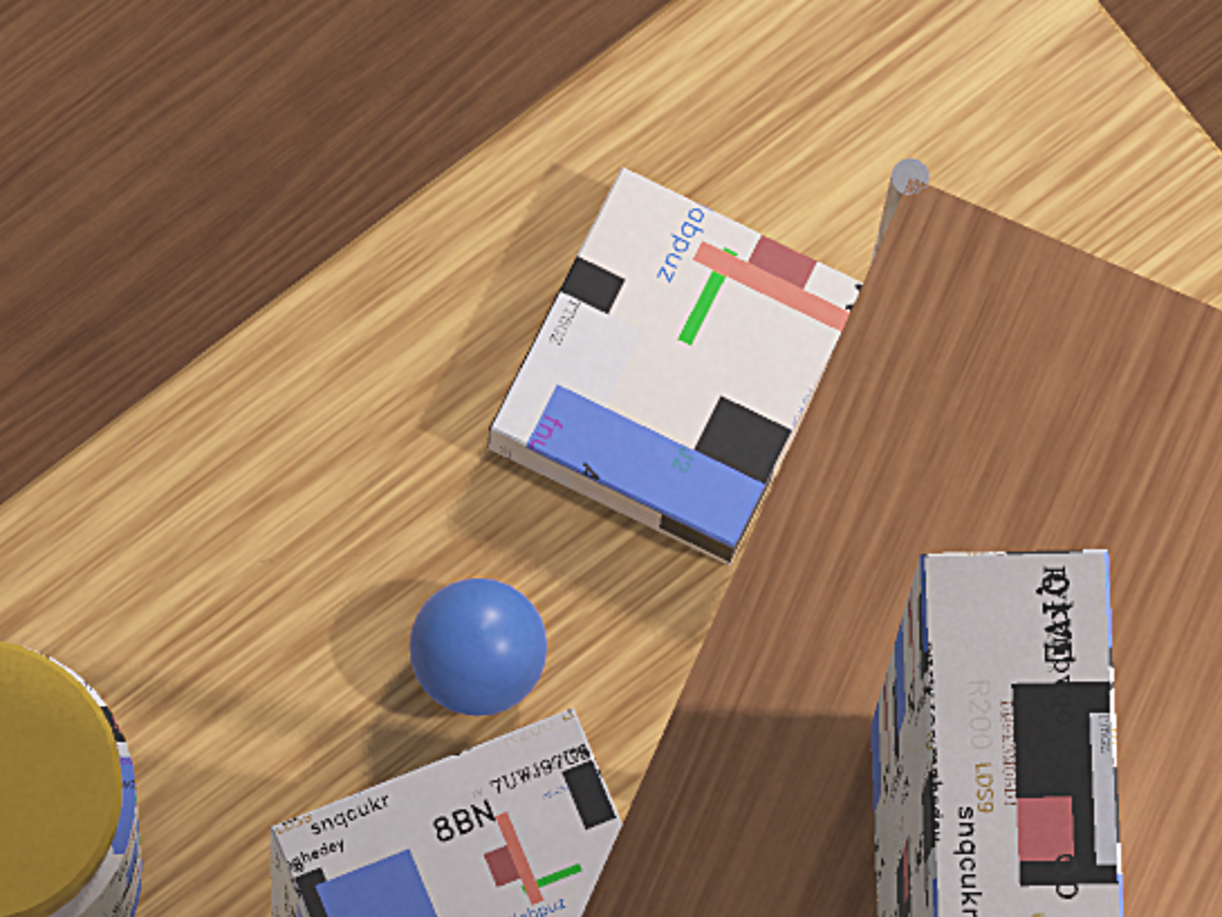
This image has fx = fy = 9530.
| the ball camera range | 2.73 meters |
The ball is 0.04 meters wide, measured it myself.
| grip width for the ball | 0.04 meters |
